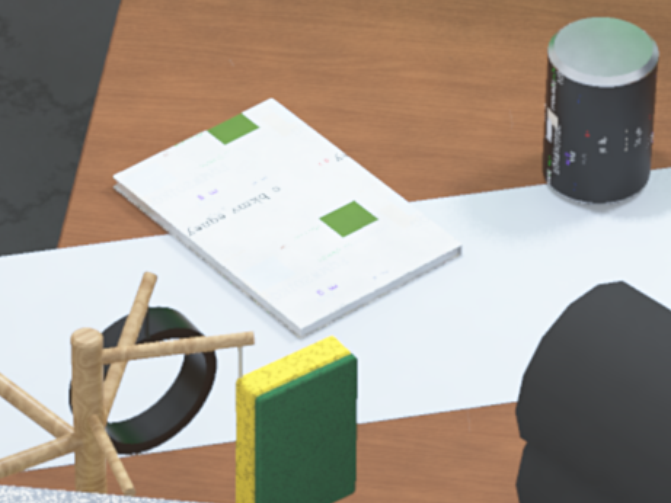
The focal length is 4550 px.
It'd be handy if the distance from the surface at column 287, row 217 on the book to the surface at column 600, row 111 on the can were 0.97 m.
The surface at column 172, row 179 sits 3.09 m from the camera.
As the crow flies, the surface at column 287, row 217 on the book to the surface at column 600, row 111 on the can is 0.22 m.
